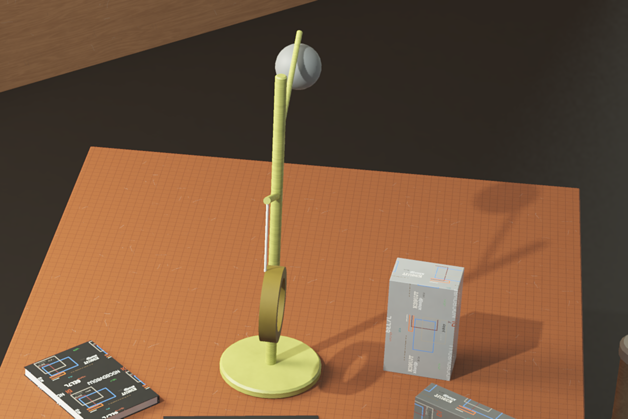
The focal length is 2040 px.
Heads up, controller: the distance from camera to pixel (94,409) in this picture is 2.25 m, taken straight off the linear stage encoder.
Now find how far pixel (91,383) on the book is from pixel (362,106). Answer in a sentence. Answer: The straight-line distance between pixel (91,383) on the book and pixel (362,106) is 1.86 m.
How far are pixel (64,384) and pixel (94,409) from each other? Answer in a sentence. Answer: A straight line from pixel (64,384) to pixel (94,409) would be 0.06 m long.
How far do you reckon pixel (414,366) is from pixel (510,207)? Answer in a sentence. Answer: As the crow flies, pixel (414,366) to pixel (510,207) is 0.42 m.
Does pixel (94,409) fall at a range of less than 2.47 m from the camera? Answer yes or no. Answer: yes
